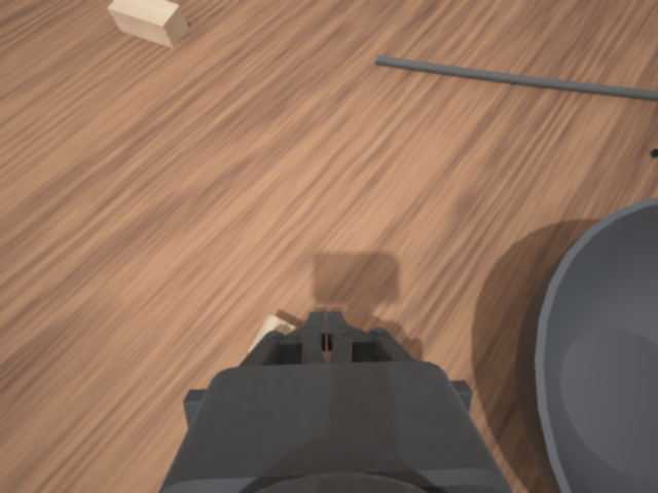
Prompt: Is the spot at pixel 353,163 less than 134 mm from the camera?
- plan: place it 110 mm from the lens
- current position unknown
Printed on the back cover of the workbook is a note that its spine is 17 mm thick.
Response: No

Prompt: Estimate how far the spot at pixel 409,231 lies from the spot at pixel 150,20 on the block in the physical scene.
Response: 234 mm

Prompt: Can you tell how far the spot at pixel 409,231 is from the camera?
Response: 188 mm

